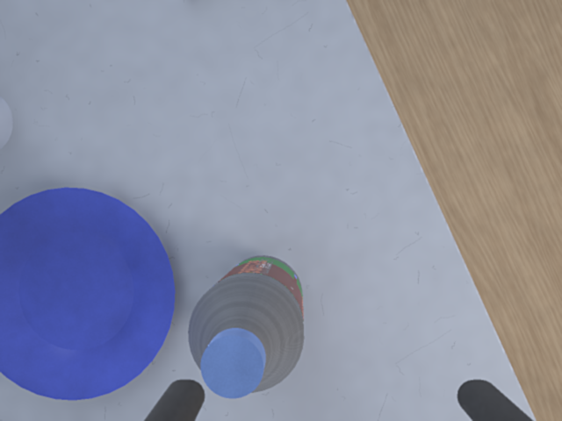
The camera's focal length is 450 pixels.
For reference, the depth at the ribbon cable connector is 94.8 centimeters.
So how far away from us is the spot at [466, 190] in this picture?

100 centimeters

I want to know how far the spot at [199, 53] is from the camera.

39.2 centimeters

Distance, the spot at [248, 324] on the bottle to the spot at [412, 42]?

93.7 centimeters

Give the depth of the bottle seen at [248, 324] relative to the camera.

23.4 centimeters

